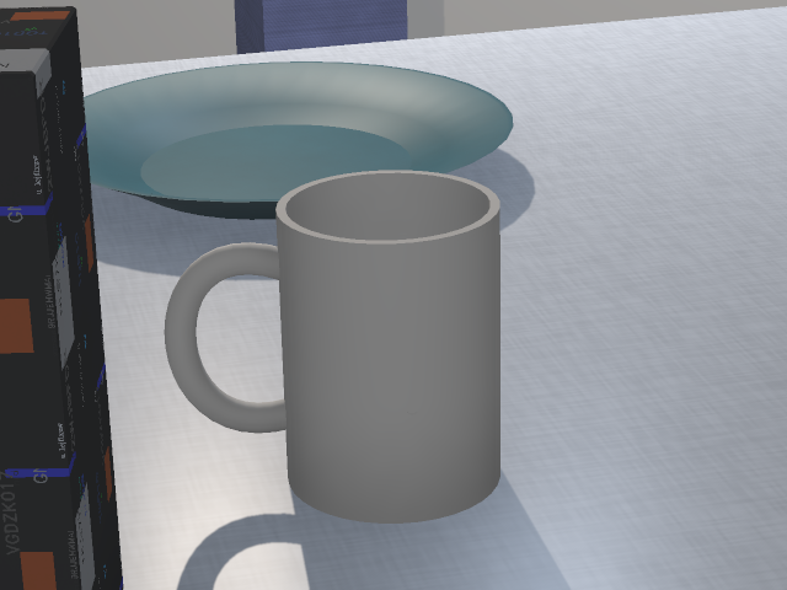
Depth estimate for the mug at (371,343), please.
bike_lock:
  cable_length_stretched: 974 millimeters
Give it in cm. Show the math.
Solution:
Actual size ≈ 10.4 cm
Endpoints: (165, 346), (499, 346)
Apparent size = 499 - 165 = 334 px
Focal length ≈ 1980 px
Distance = focal length × actual size / apparent size = 1980 × 10.4 / 334 = 61.7 cm
